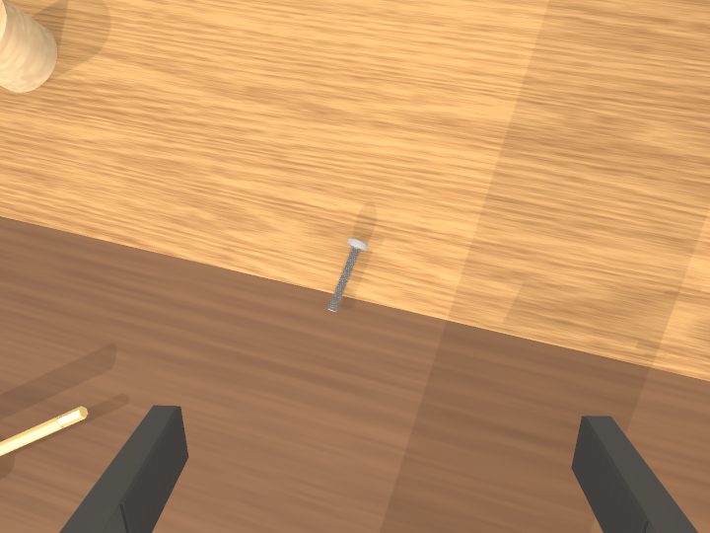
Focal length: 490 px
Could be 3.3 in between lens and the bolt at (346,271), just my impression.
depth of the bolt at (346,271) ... 7.3 in
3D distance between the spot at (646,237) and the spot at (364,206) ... 4 in
